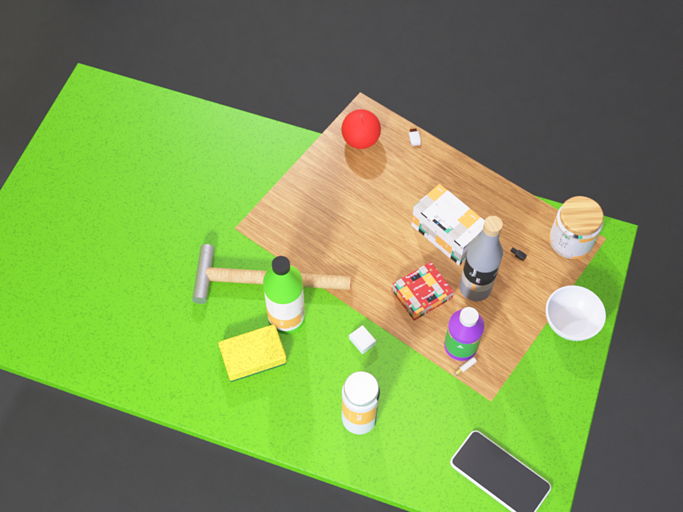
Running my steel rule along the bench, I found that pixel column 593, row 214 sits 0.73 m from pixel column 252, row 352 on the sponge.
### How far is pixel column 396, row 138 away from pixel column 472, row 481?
0.78 m

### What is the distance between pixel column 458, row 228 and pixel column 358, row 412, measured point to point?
0.46 m

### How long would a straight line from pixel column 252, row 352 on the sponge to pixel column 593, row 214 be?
0.73 m

